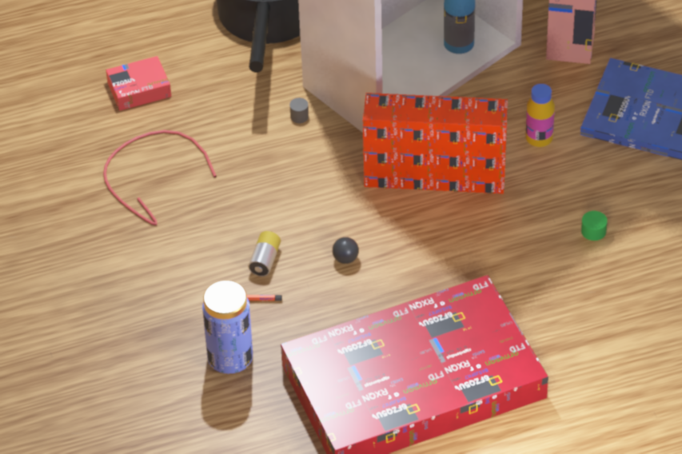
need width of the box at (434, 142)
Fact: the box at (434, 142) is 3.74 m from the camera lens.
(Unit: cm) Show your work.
Depth = 374.0 cm (your figure)
Endpoints: (363, 139), (505, 146)
Span in pixels = sqrt((505 - 363)^2 + (146 - 139)^2) = 142 px
Focal length ≈ 2540 px
True span = depth * span in pixels / focal length = 374.0 * 142 / 2540 = 20.9 cm
